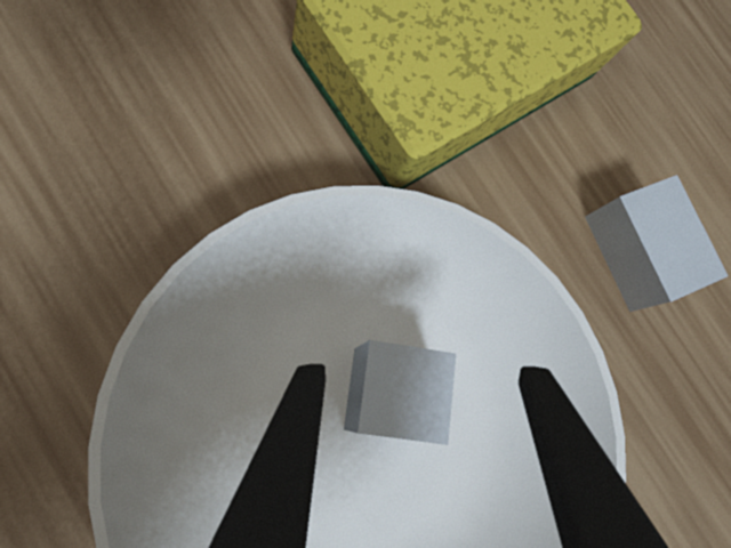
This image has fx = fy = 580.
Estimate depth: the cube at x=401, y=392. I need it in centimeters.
17.5
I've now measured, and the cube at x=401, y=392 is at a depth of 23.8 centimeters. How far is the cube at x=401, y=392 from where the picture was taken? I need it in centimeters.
23.8
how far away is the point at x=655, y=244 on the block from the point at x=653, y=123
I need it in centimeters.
9.7
